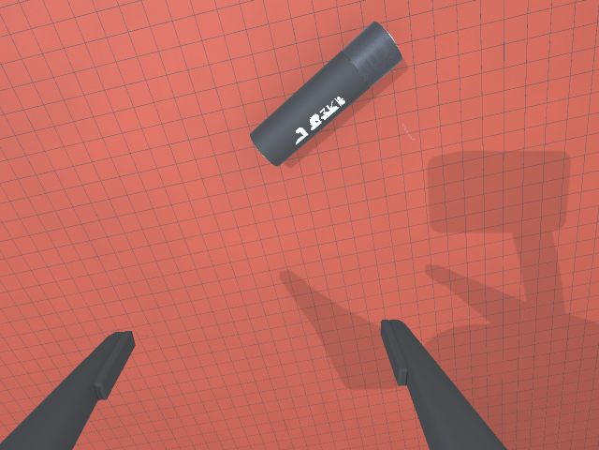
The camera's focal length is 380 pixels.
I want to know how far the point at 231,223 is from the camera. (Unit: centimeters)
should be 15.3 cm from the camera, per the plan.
18.9 centimeters from the camera.
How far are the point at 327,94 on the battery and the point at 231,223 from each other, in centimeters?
My estimate is 7.8 centimeters.
